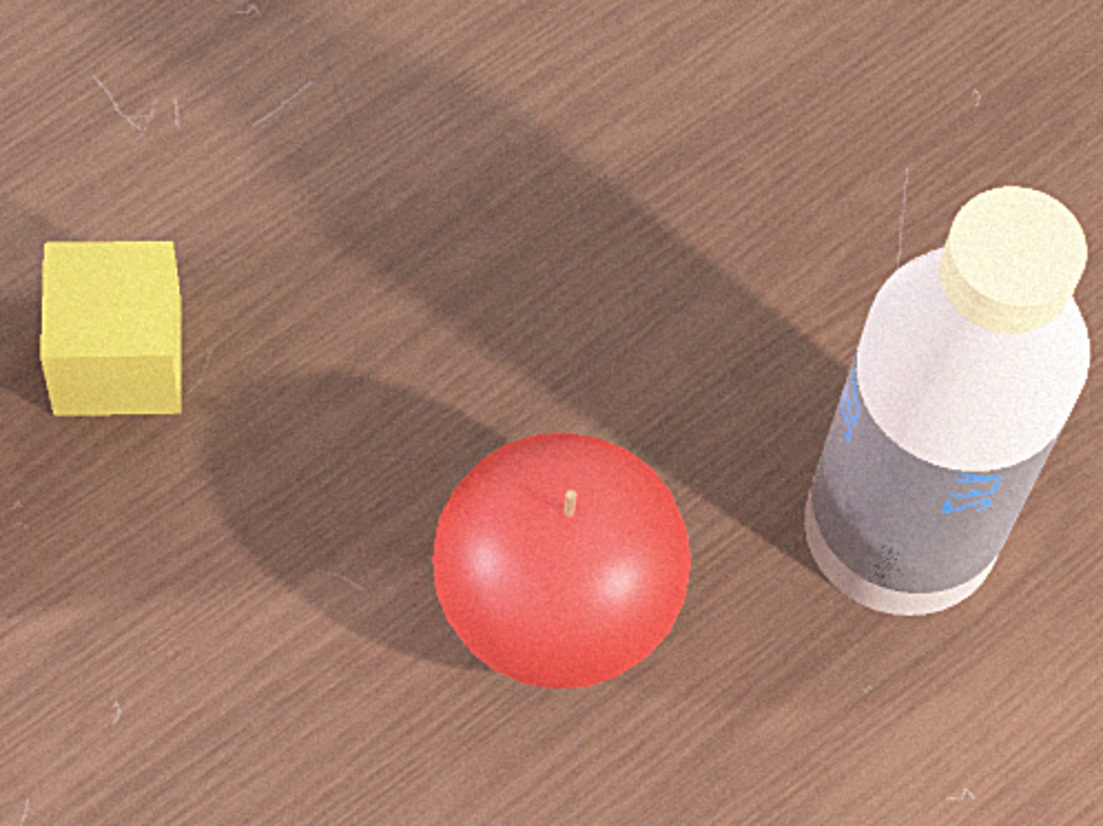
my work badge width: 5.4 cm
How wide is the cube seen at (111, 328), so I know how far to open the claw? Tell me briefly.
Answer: Around 3.6 cm across.
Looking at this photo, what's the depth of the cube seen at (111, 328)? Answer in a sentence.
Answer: I'd say 75.2 cm.
